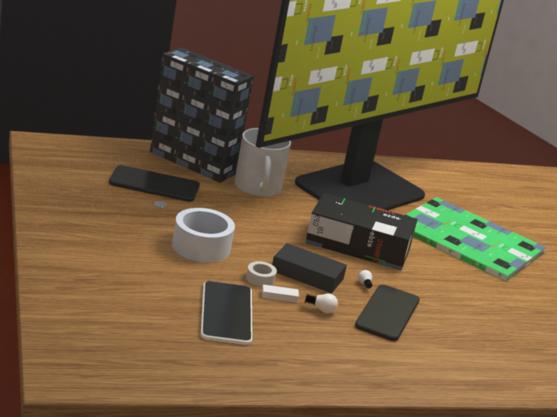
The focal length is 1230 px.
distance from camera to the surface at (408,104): 7.7ft
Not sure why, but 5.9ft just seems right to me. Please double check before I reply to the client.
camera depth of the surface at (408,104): 7.7ft
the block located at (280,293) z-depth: 6.4ft
